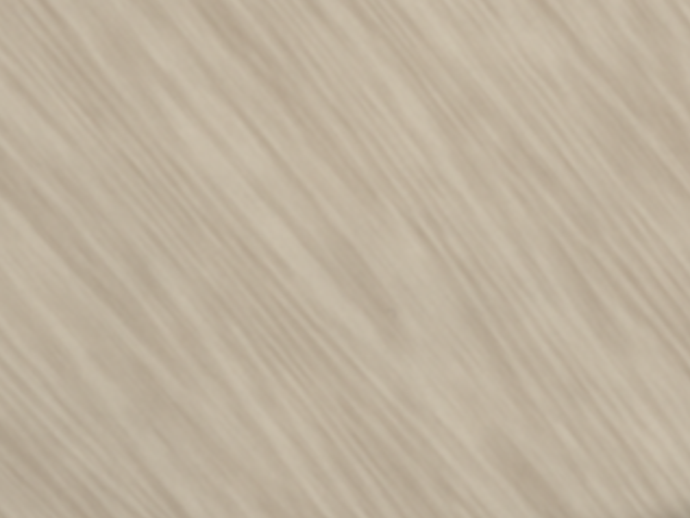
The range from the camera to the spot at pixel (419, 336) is 213 mm.
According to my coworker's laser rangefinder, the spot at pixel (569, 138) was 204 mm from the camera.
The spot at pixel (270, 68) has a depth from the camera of 209 mm.
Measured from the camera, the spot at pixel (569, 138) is 204 mm away.
